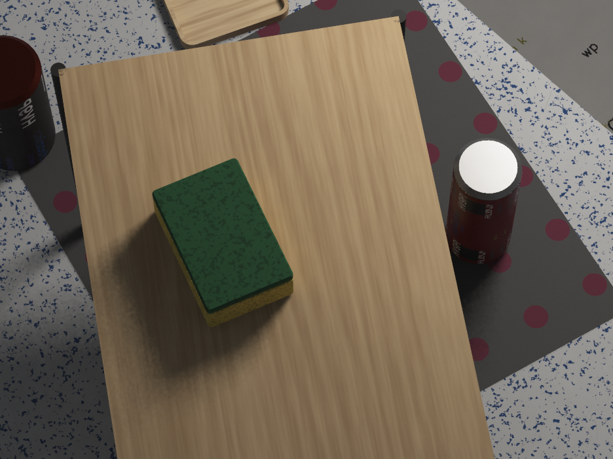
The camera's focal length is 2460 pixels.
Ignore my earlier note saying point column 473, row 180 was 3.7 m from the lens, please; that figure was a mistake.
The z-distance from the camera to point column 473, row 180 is 1.9 m.
